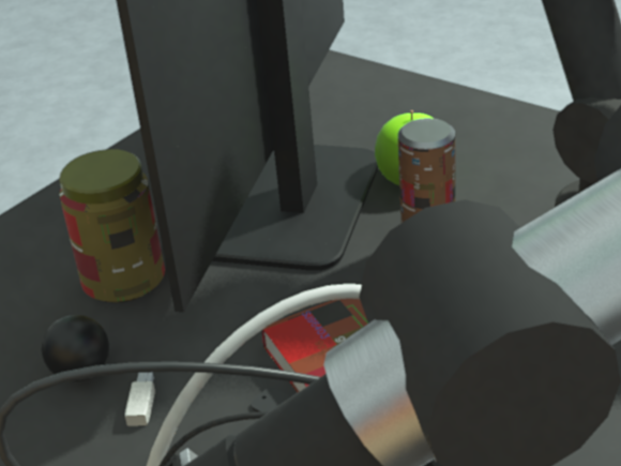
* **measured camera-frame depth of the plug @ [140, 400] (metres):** 0.934
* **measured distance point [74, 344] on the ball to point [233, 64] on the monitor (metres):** 0.276
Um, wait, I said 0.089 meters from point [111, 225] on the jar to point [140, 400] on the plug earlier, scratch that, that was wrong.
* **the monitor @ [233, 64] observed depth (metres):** 0.98
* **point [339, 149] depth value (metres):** 1.246
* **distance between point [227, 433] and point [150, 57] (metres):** 0.311
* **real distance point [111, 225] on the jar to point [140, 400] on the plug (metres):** 0.168
